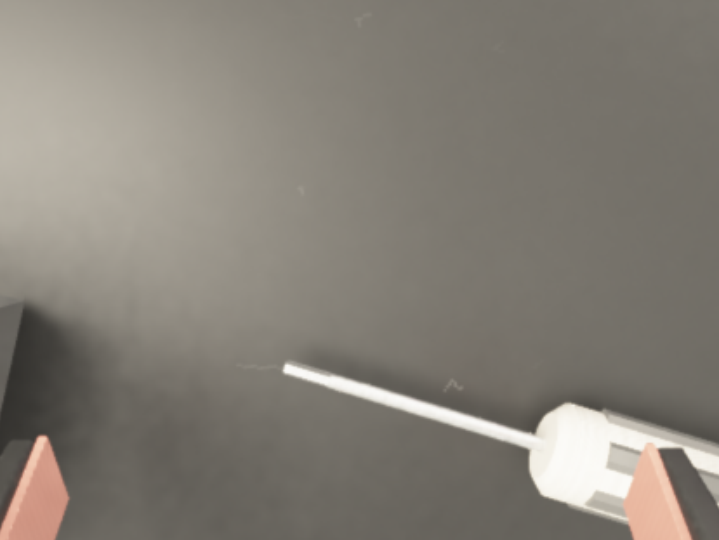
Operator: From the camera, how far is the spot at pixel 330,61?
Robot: 17.5 centimetres
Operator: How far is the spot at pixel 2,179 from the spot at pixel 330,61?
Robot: 7.7 centimetres
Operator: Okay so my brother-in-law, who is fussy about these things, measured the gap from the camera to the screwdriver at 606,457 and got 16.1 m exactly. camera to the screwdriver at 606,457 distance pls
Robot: 16.1 m can't be right. It looks like about 16.1 centimetres.
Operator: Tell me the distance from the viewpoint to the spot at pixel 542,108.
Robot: 17.7 centimetres
